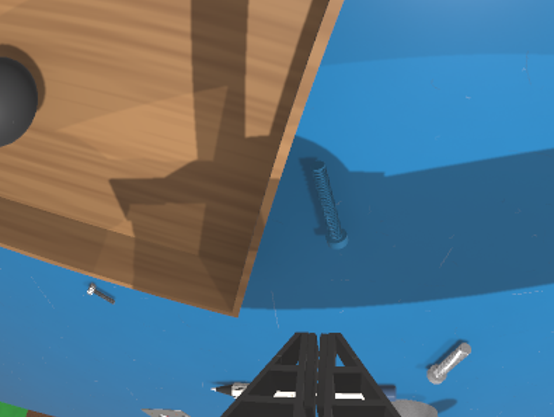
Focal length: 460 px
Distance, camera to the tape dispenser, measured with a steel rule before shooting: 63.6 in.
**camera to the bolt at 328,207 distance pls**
7.1 in

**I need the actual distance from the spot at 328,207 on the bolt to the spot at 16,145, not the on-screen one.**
5.8 in

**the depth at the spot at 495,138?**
6 in

